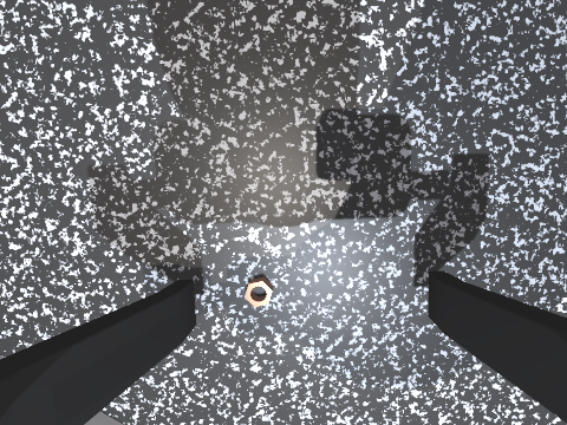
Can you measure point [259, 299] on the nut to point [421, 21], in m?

~0.162 m

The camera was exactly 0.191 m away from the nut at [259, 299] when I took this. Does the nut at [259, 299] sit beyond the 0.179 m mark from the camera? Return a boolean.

true

